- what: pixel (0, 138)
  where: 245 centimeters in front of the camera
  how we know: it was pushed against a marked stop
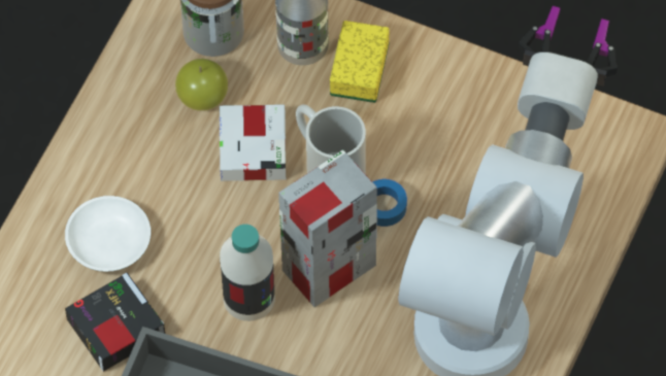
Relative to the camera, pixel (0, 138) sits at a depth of 245 centimeters.
